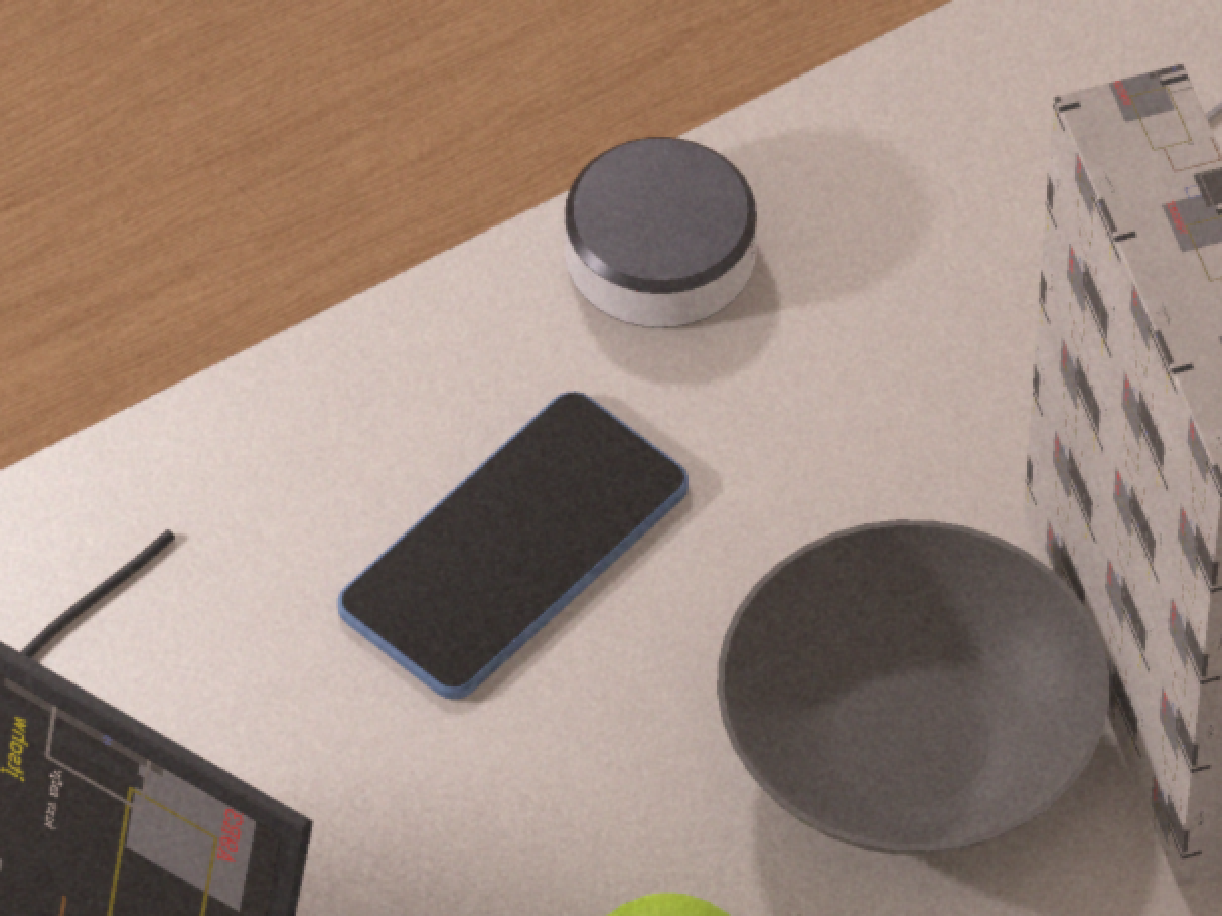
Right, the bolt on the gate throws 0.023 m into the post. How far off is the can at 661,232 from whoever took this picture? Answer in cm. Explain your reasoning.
Physical size ~ 8.4 cm
Endpoints: (564, 232), (755, 232)
Size in the image = 755 - 564 = 191 px
Focal length ~ 8300 px
Depth = focal length * physical size / size in the image = 8300 * 8.4 / 191 = 365.0 cm
